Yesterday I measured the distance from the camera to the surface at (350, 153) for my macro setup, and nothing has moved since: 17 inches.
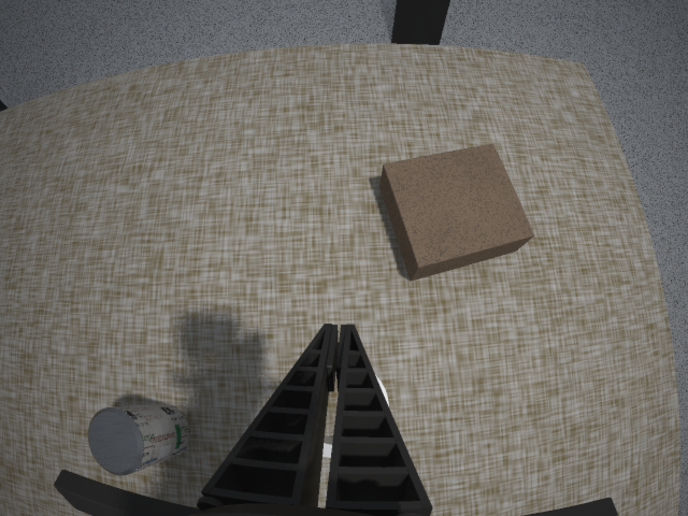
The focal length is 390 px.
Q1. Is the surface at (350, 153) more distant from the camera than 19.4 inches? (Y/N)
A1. N

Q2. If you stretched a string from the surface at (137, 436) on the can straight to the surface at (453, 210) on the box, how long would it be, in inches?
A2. 13.3 inches

